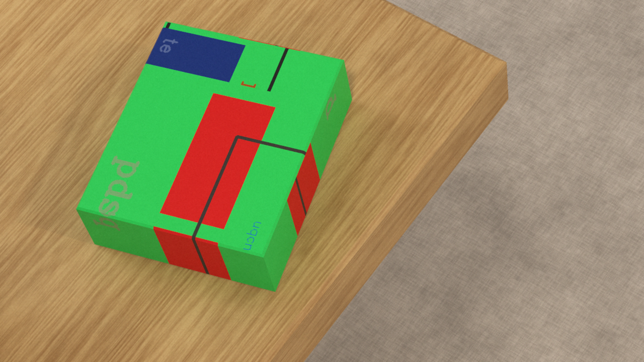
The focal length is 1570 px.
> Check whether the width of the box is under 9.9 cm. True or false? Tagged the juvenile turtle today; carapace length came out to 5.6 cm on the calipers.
true
